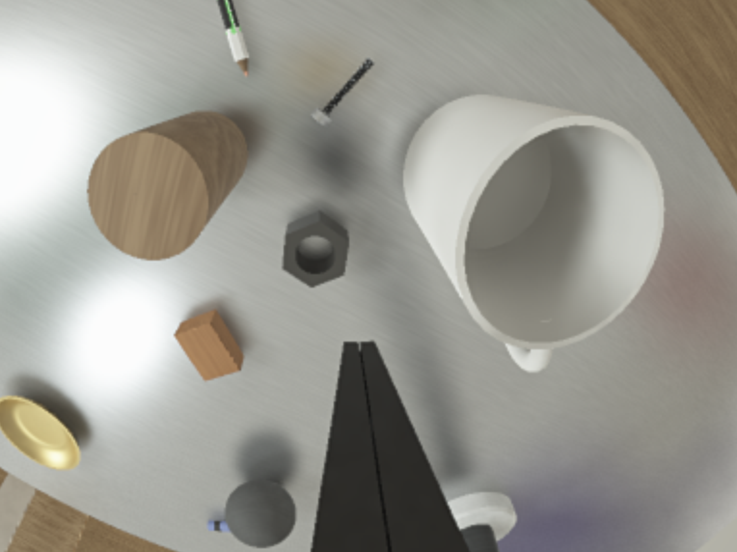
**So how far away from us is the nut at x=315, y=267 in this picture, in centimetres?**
22.4

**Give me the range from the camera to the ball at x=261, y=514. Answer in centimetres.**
26.9

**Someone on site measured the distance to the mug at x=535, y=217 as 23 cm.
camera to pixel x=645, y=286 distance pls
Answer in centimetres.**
26.7

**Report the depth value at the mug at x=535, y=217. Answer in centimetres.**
23

